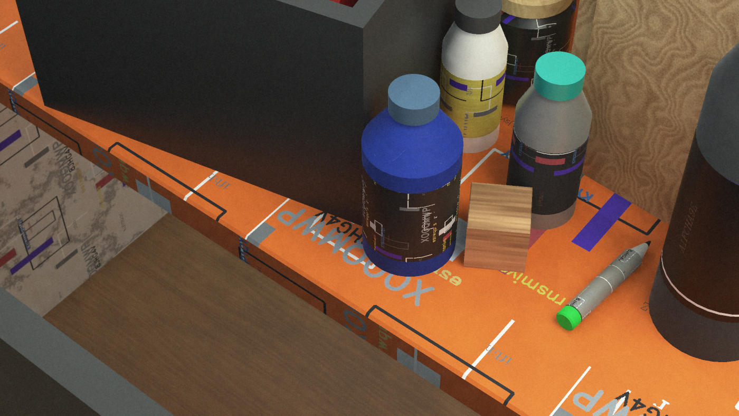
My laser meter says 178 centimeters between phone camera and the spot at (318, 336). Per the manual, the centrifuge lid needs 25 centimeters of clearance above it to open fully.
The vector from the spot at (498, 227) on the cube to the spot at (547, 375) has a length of 10 centimeters.
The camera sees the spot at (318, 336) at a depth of 178 centimeters.
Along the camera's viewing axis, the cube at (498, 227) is 76 centimeters out.
